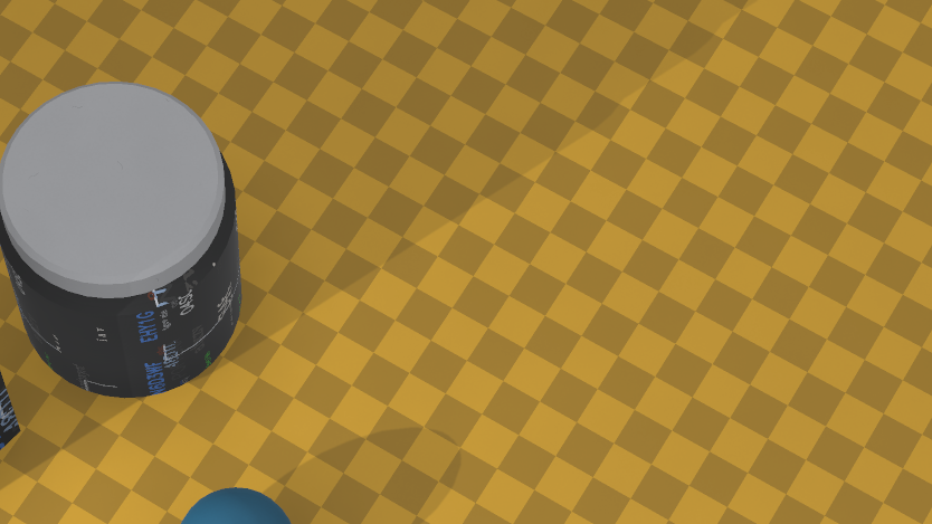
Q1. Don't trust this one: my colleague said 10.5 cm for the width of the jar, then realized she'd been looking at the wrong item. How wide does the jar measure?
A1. The span of the jar from edge to edge is 8.1 cm.

